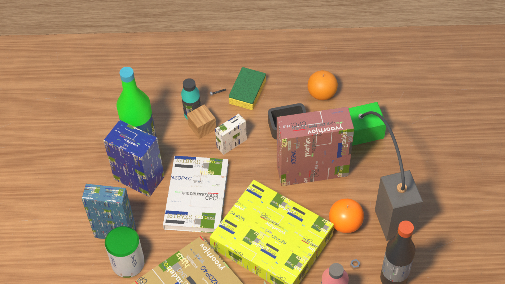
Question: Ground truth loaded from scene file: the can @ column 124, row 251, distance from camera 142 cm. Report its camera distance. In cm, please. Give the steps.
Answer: Depth: about 142.0 cm (from the question)
No estimate is needed, so the answer is 142.0 cm.
